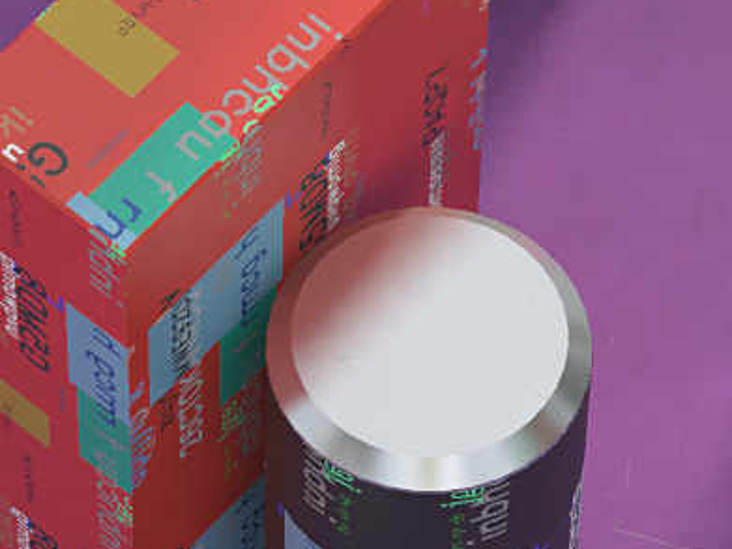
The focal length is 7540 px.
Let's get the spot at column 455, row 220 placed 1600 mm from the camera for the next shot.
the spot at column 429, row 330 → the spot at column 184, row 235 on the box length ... 55 mm
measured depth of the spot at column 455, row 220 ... 1233 mm
